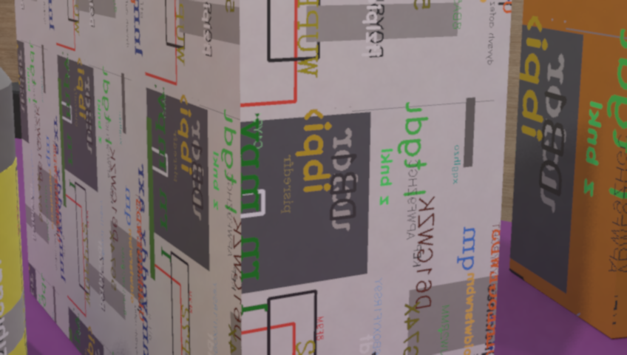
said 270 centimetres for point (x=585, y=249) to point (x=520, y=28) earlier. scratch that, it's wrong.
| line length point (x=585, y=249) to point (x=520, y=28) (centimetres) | 222 |
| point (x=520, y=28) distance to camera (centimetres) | 247 |
